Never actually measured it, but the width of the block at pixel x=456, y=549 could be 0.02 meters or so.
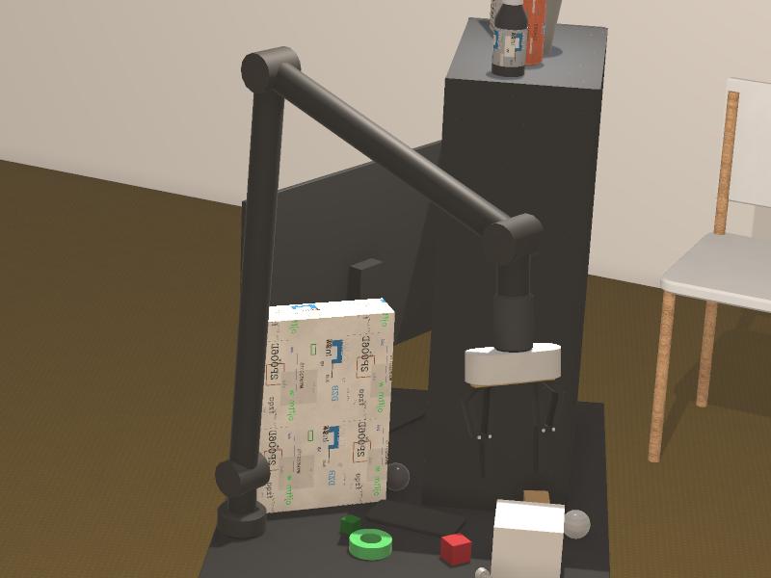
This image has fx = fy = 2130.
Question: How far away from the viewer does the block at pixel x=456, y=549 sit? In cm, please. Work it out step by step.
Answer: Physical size: about 4.3 cm
Opposite edges: (440, 549), (470, 549)
Size in the image = 470 - 440 = 30 px
Distance = focal length * physical size / size in the image = 2130 * 4.3 / 30 = 305.3 cm
